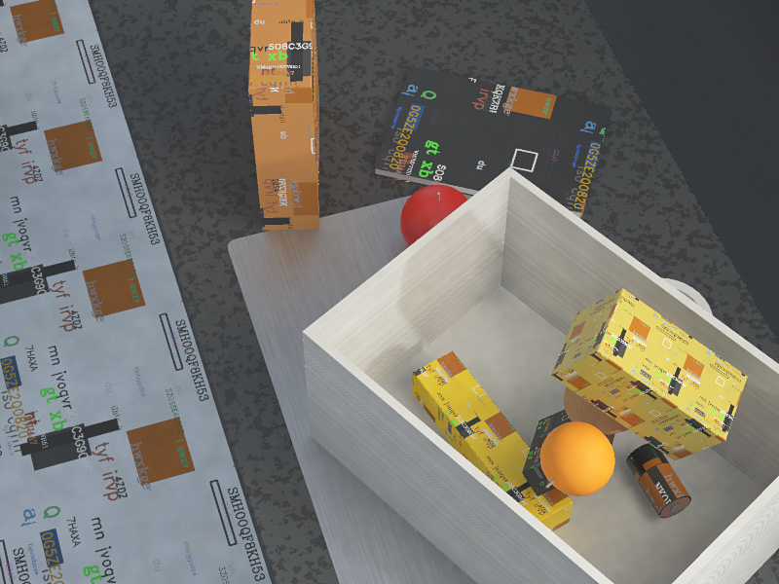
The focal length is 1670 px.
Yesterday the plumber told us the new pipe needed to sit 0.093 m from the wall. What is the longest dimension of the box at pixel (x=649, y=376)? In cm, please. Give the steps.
Distance from the camera ~ 138.1 cm
Endpoints: (573, 322), (728, 429)
Size in the image = sqrt((728 - 573)**2 + (429 - 322)**2) = 188 px
True size = distance from the camera * size in the image / focal length = 138.1 * 188 / 1670 = 15.5 cm
